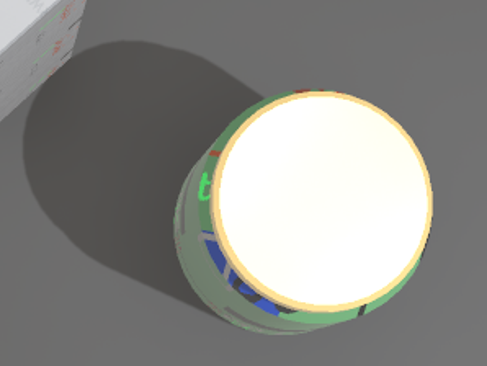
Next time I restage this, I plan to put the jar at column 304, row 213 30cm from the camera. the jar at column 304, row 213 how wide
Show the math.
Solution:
Distance ≈ 85.2 cm
Opposite edges: (265, 100), (338, 322)
Size in pixels = √((338 − 265)² + (322 − 100)²) = 234 px
Focal length ≈ 2700 px
Physical size = distance × size in pixels / focal length = 85.2 × 234 / 2700 = 7.4 cm
